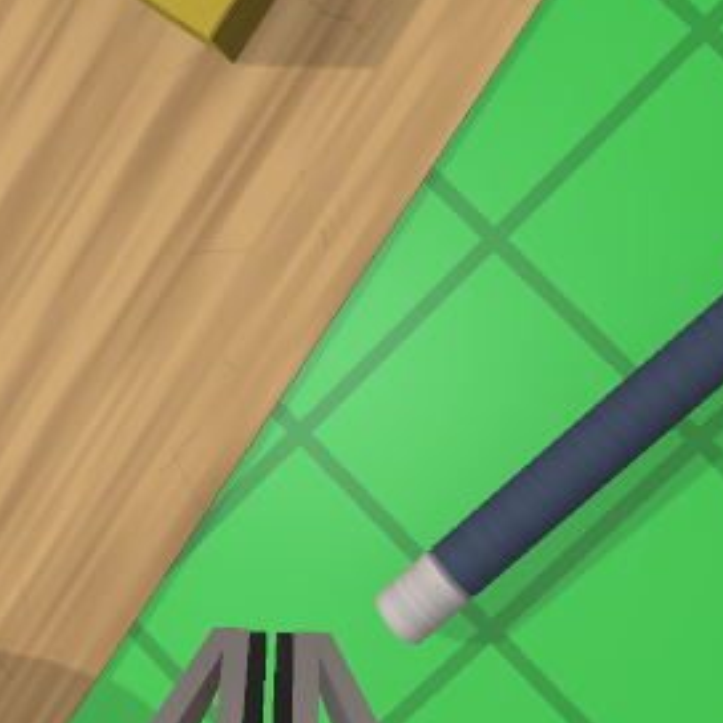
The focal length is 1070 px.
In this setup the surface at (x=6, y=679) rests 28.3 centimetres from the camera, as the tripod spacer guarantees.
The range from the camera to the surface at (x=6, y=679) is 28.3 centimetres.
